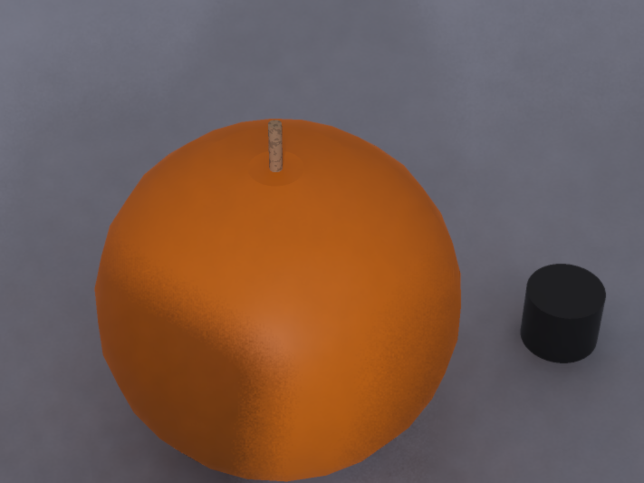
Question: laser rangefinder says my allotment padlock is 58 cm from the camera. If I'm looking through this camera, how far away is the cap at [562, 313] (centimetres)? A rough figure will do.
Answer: 30 cm.

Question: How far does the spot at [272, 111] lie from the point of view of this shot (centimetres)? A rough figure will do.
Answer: 38 cm.

